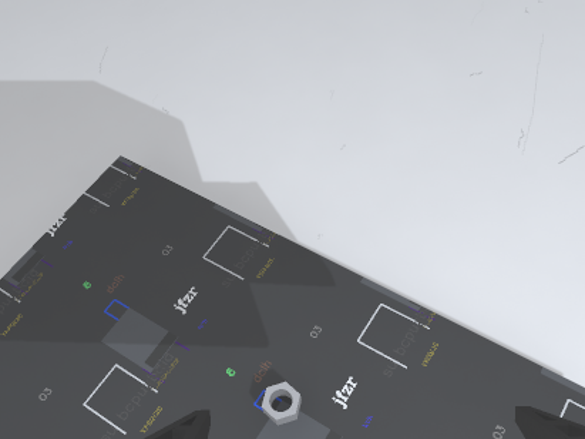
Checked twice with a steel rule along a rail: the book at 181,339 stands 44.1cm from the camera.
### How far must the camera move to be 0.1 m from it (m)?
0.341

